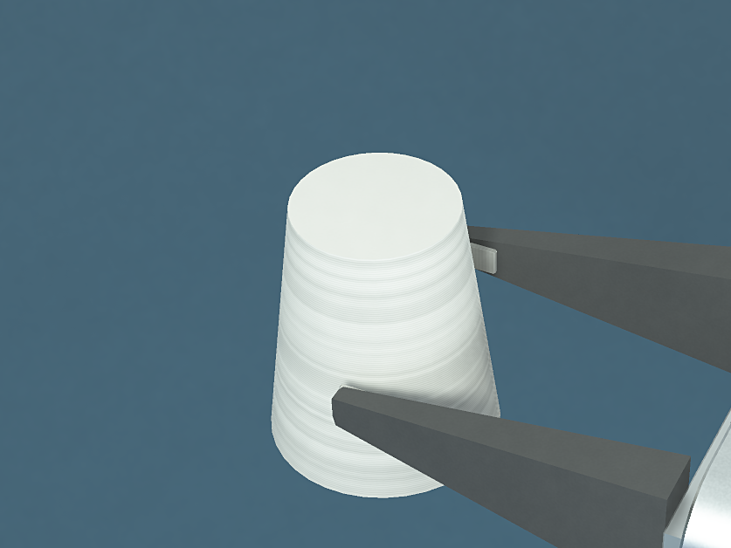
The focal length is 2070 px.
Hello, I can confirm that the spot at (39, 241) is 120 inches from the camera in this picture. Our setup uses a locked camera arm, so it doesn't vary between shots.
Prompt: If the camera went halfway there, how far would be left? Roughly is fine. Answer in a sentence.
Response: That comes to 60 inches.

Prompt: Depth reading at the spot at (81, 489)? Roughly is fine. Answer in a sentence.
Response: Along the camera's viewing axis, the spot at (81, 489) is 105 inches out.

